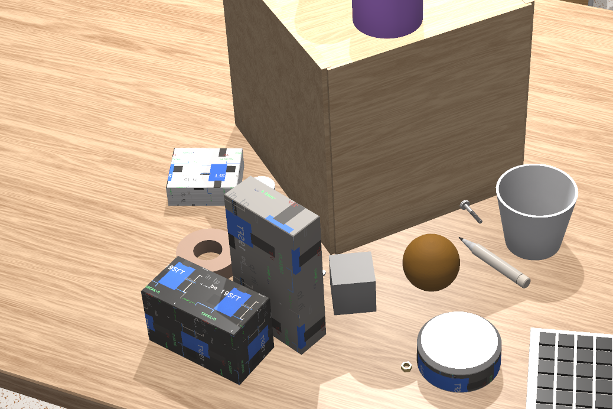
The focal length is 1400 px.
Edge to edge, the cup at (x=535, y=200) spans 0.08 m.
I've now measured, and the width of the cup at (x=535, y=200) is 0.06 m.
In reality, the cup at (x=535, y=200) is 0.06 m wide.
